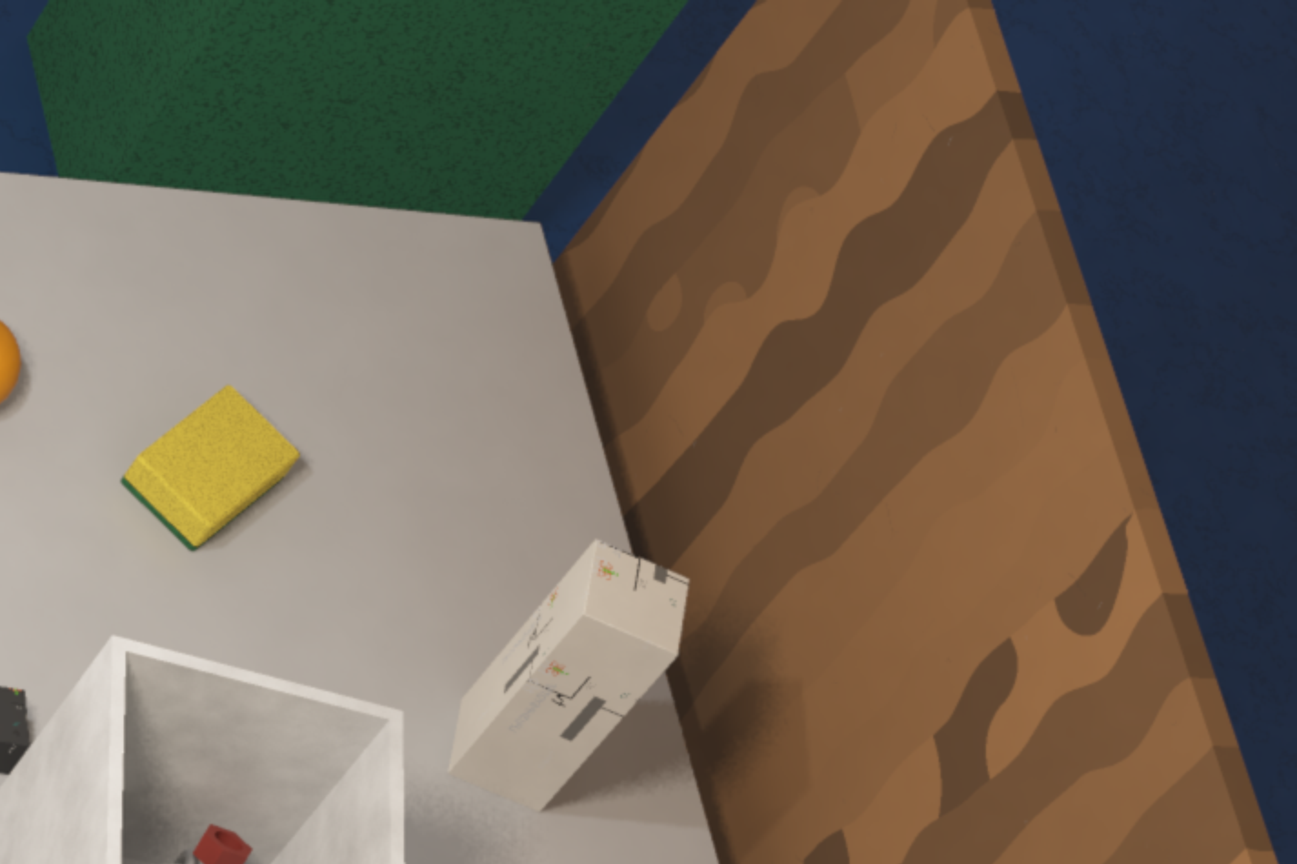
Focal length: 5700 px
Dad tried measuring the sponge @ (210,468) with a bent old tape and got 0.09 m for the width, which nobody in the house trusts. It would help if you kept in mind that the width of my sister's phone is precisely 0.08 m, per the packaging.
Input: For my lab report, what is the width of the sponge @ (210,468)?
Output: 0.08 m
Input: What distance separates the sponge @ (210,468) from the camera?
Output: 3.91 m
